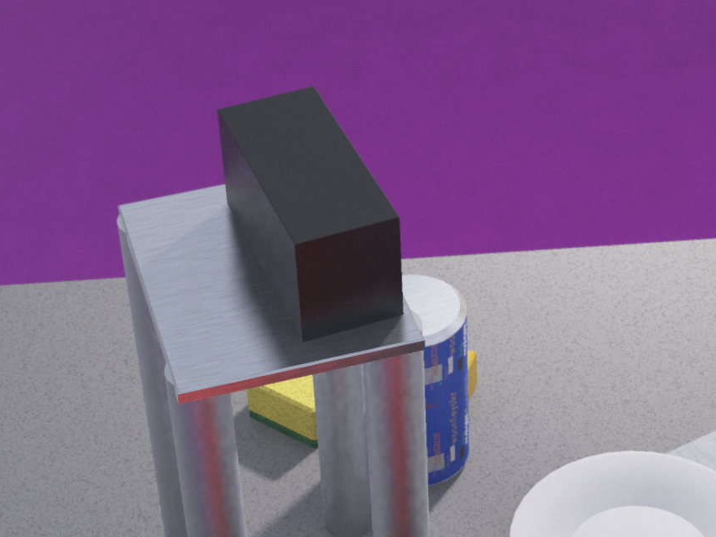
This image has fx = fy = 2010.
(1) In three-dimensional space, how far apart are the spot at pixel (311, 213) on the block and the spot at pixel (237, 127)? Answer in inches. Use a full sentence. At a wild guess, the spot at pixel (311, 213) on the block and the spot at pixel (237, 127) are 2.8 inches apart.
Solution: A string stretched from the spot at pixel (311, 213) on the block to the spot at pixel (237, 127) would measure 3.3 inches.
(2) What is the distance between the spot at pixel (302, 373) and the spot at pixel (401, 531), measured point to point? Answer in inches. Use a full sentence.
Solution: Going straight from the spot at pixel (302, 373) to the spot at pixel (401, 531) covers 5.1 inches.
